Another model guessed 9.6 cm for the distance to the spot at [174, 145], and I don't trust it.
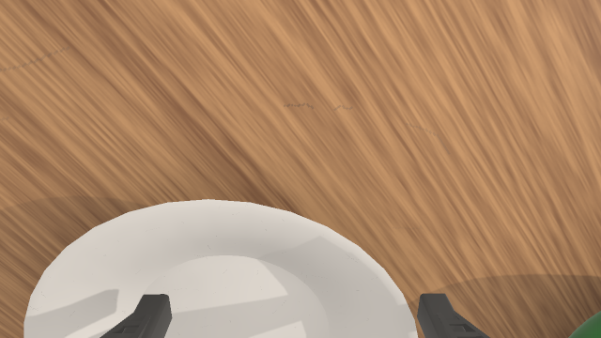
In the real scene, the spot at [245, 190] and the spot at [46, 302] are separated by 7.6 cm, point to point.
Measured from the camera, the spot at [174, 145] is 12.8 cm away.
